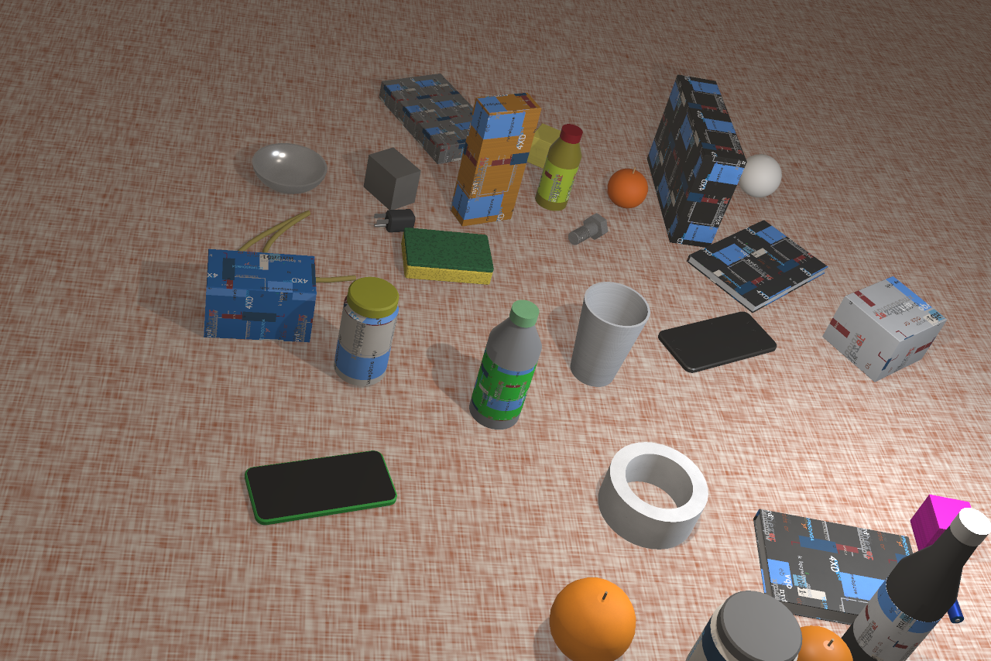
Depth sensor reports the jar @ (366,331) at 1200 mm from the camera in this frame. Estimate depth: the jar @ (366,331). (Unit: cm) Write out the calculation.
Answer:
Depth = 120.0 cm, as given
No estimate is needed, so the answer is 120.0 cm.
